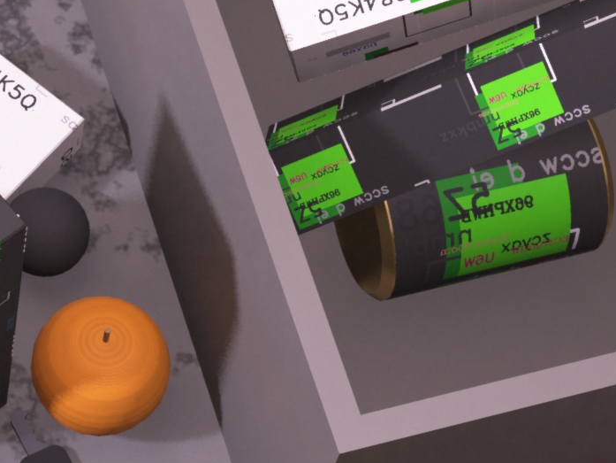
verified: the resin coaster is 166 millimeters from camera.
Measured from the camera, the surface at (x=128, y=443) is 1116 millimeters away.
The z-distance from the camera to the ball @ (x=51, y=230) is 1114 millimeters.
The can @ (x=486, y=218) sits 1115 millimeters from the camera.
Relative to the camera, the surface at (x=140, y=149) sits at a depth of 1159 millimeters.
